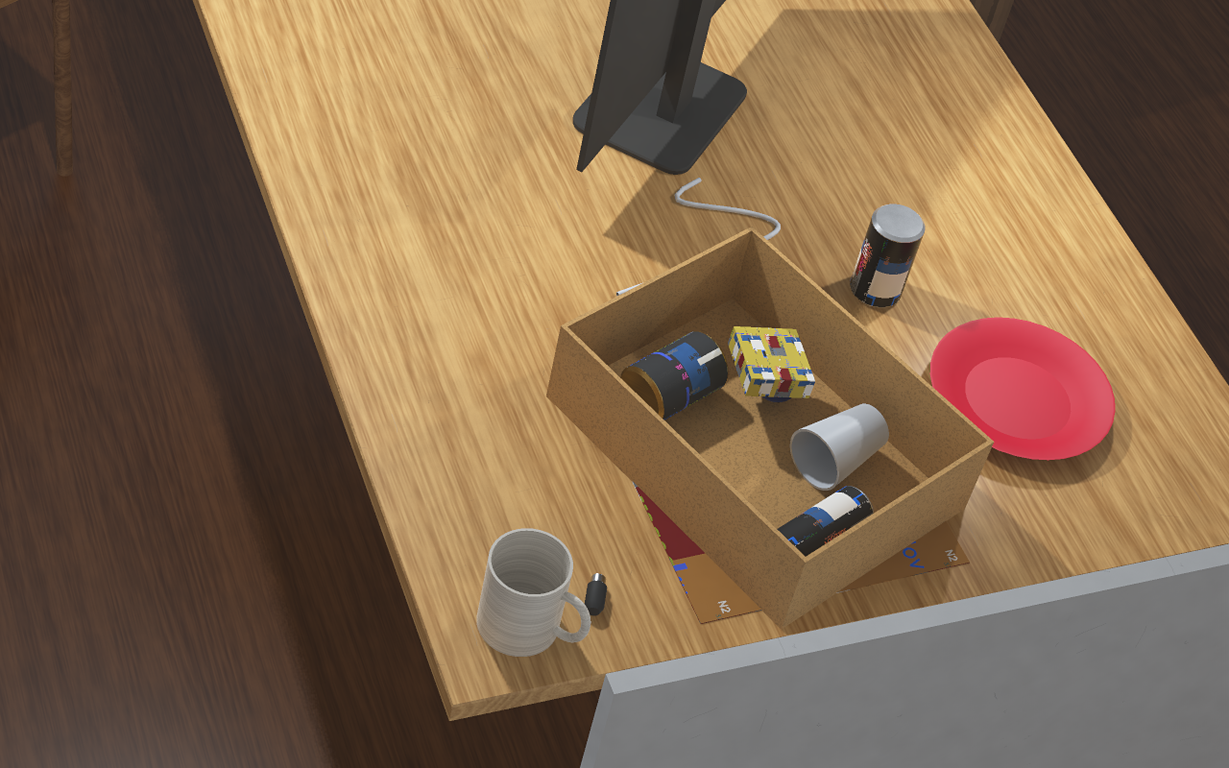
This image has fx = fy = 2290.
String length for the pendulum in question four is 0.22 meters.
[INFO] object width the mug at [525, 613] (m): 0.1
